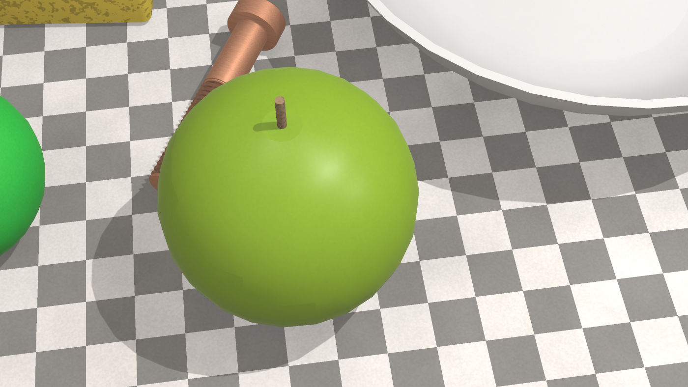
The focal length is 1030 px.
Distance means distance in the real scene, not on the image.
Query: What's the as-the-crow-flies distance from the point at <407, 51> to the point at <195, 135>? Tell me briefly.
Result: Just about 0.117 meters.
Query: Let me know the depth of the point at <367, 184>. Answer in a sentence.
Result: It's roughly 0.26 meters from the lens.
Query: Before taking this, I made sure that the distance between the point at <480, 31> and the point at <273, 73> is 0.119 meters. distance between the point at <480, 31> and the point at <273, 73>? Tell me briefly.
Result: Straight line: 0.119 meters.
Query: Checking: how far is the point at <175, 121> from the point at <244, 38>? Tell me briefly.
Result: Straight line: 0.039 meters.
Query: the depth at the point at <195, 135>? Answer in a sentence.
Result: It's 0.291 meters away.
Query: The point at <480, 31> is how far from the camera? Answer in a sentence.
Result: It's 0.392 meters away.
